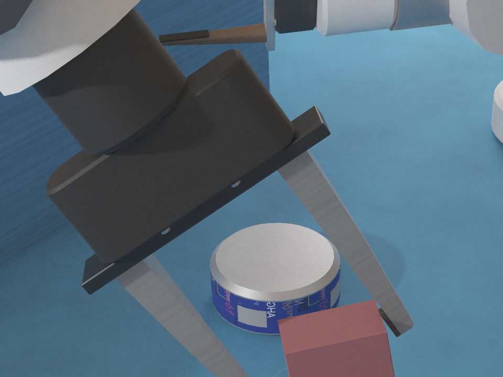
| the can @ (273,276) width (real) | 8.3 cm. |
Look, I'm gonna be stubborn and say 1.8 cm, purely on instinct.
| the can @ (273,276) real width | 8.3 cm. |
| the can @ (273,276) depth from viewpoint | 68.4 cm. |
